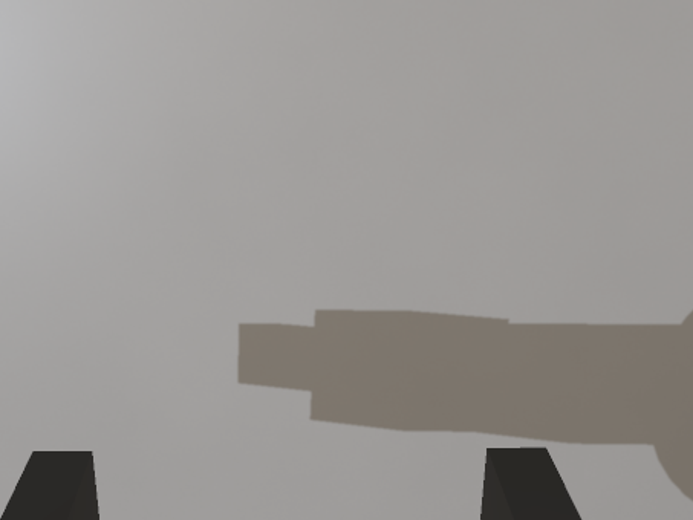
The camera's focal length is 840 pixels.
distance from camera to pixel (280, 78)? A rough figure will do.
About 18 cm.
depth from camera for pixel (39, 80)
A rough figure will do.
About 17 cm.
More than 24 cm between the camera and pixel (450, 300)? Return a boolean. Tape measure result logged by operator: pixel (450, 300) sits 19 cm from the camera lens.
False.
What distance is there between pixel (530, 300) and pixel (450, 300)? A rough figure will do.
About 2 cm.
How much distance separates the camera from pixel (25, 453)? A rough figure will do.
About 20 cm.
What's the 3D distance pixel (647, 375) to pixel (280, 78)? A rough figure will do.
About 11 cm.
